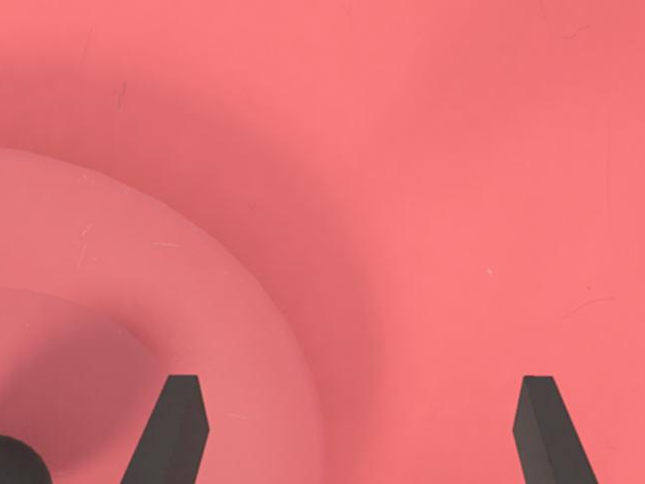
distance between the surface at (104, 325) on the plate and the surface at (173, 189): 2in.
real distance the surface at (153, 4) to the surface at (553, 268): 6in.
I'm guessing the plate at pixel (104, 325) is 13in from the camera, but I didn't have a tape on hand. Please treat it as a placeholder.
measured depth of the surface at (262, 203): 8in.
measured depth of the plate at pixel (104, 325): 8in.
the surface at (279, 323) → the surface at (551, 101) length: 5in.
